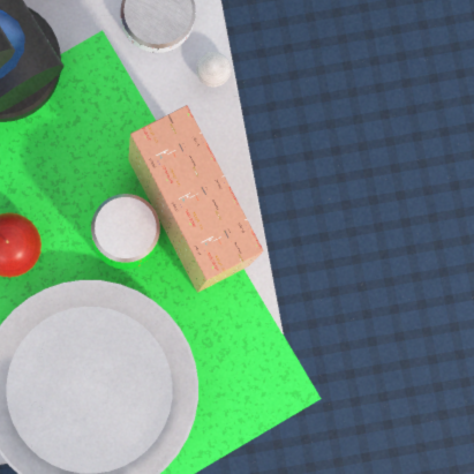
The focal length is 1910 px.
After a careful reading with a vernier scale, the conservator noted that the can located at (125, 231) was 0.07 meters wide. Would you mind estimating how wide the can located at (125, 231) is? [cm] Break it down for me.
Physical size = 7.0 cm (given)
There's nothing to calculate: the width is 7.0 cm.
